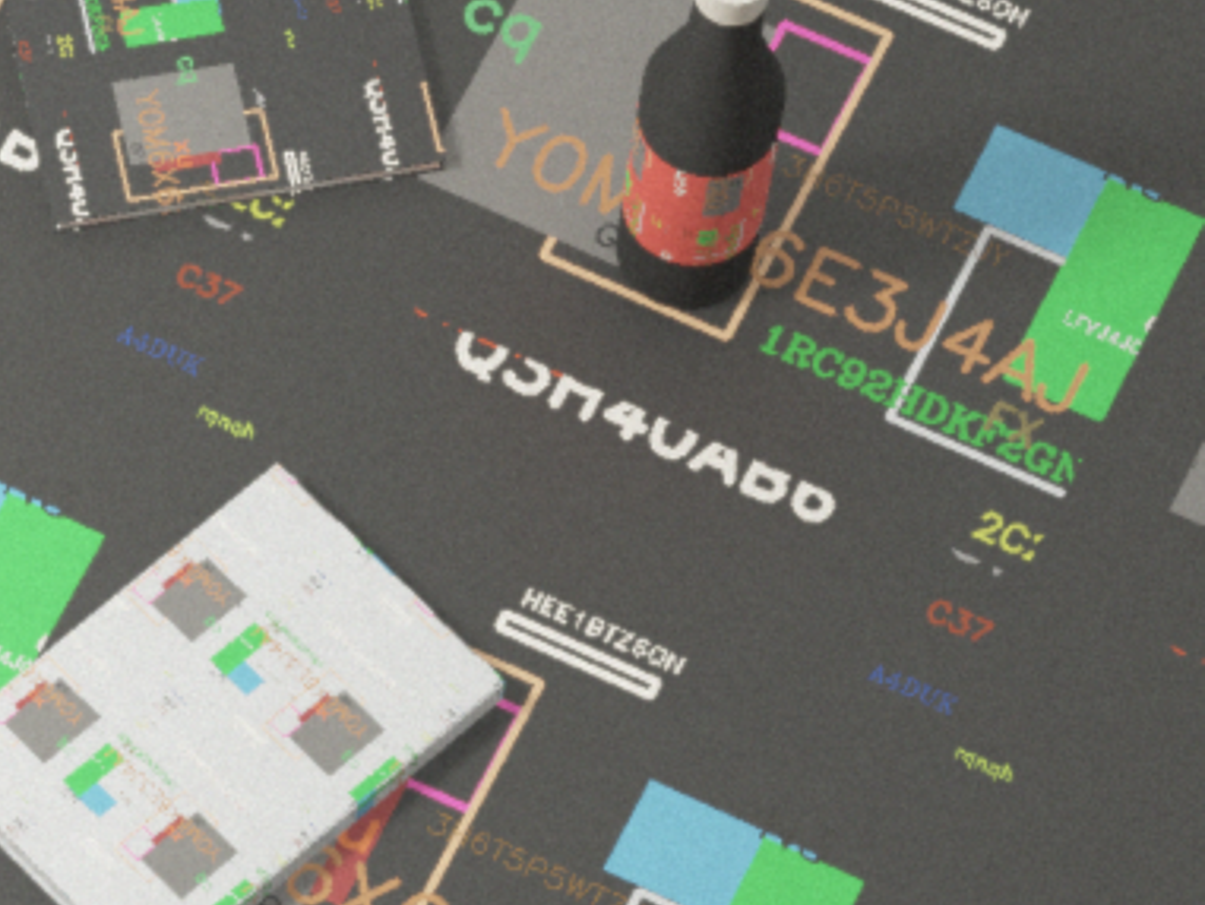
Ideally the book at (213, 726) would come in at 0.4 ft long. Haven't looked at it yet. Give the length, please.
Around 0.7 ft.
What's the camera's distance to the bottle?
Around 11.7 ft.
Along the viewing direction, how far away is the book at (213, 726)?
Around 11.8 ft.
